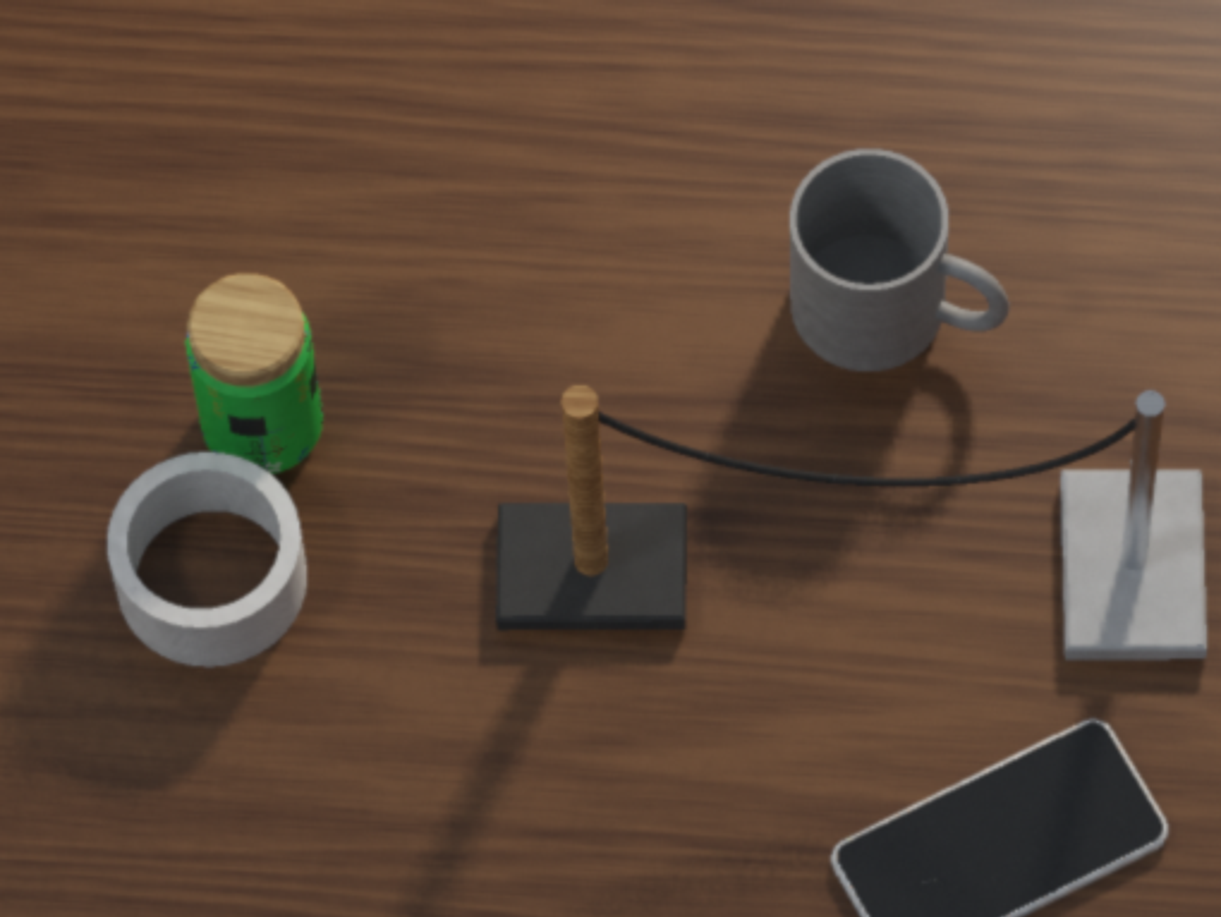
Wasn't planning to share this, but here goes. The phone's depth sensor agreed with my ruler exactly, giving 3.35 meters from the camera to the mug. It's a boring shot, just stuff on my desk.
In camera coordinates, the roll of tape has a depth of 3.27 meters.
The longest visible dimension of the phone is 0.15 meters.
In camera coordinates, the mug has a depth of 3.35 meters.
